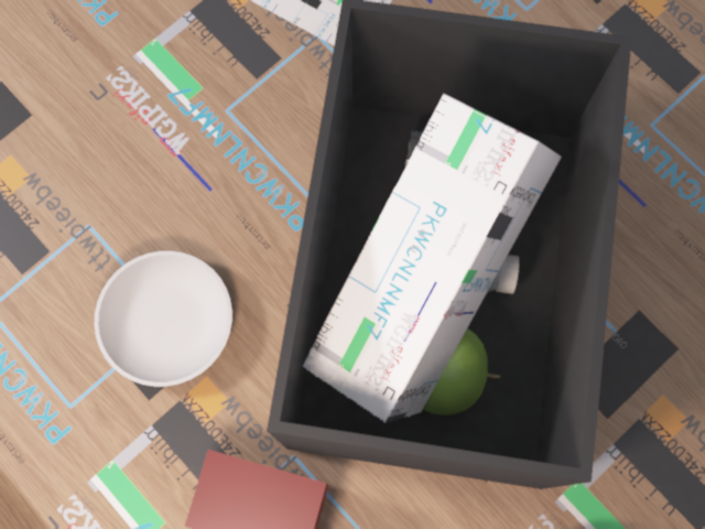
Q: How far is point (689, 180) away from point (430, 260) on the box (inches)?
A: Around 11.9in
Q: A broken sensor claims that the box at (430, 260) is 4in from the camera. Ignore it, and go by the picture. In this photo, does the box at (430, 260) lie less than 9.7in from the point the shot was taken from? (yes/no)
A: No
